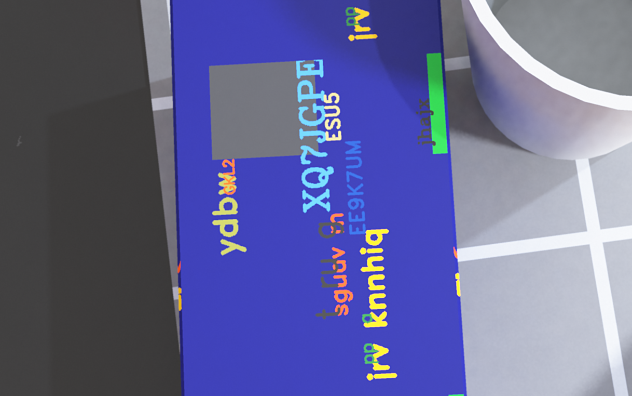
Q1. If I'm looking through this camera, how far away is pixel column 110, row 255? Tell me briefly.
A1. I'd say 15.5 in.

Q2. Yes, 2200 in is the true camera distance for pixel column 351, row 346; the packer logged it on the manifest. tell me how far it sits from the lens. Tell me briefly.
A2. 2200 in can't be right. It looks like about 12.1 in.

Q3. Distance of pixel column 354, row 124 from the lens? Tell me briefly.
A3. About 12.5 in from the camera.

